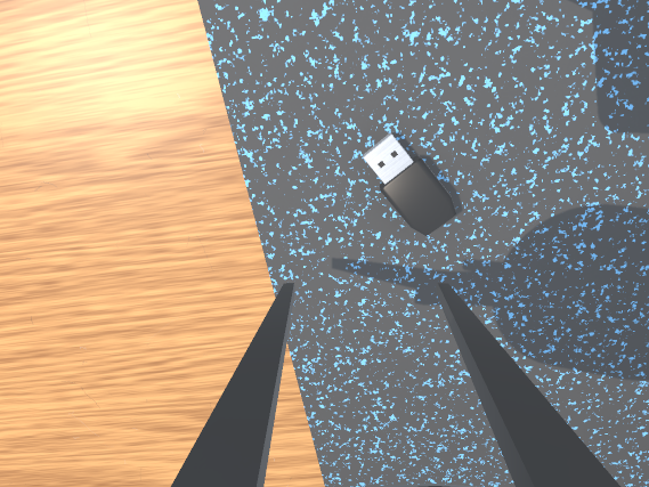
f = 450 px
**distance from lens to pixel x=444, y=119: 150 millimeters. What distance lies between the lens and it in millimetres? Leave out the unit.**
150

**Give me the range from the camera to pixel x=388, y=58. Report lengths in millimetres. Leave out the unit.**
144

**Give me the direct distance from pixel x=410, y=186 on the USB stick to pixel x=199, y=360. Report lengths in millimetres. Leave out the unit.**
115

